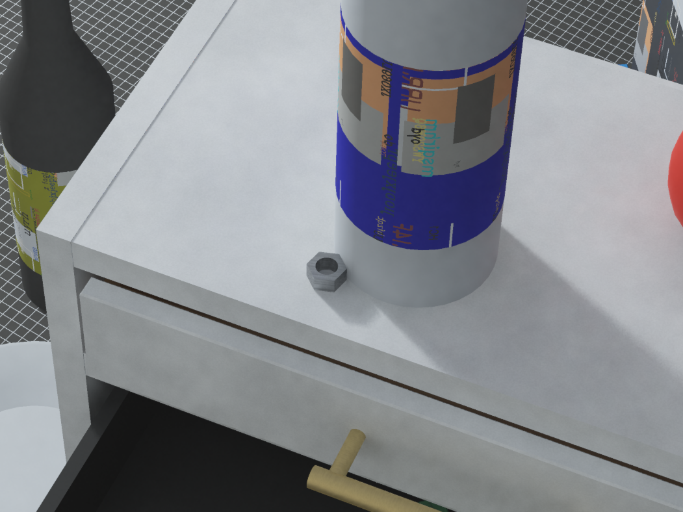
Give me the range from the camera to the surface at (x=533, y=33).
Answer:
1726 mm.
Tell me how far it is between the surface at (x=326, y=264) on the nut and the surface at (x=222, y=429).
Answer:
178 mm.
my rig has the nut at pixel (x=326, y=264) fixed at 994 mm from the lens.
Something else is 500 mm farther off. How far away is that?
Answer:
1494 mm.
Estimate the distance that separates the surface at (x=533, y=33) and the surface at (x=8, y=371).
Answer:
521 mm.
